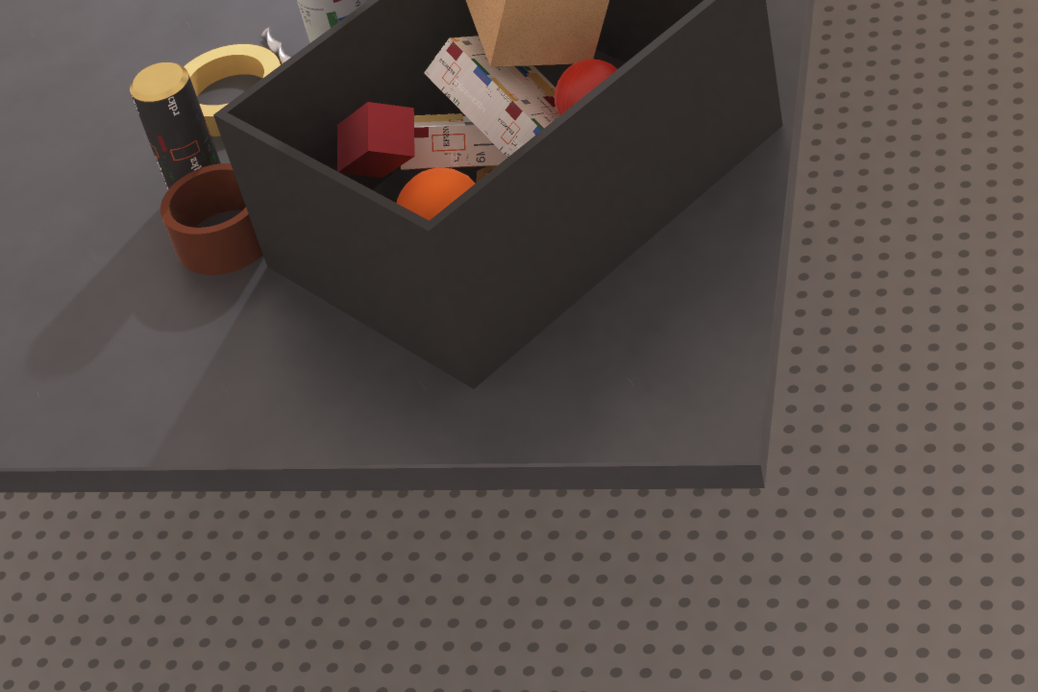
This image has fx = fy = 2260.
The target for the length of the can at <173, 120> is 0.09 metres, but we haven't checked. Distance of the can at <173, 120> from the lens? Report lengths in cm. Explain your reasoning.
Real size: about 9.9 cm
Edges: (152, 65), (193, 170)
Size in pixels = sqrt((193 - 152)^2 + (170 - 65)^2) = 113 px
Distance from the camera = focal length * real size / size in pixels = 2260 * 9.9 / 113 = 198.0 cm
